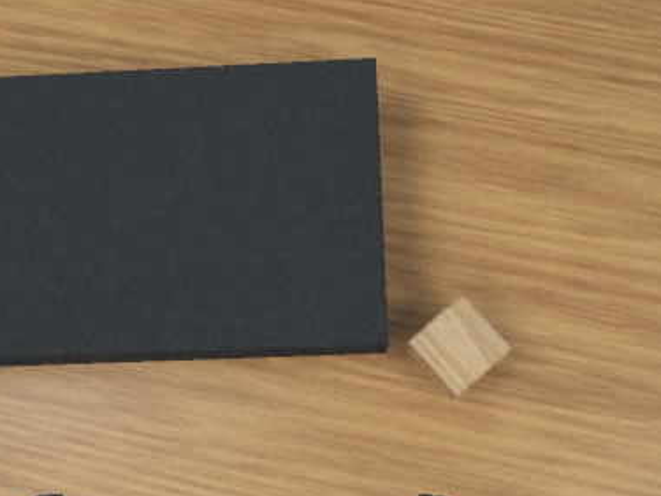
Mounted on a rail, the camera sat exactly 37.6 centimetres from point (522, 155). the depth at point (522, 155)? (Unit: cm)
37.6 cm
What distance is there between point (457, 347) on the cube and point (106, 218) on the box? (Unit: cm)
14.6 cm
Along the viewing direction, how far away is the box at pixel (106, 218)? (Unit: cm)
33.1 cm
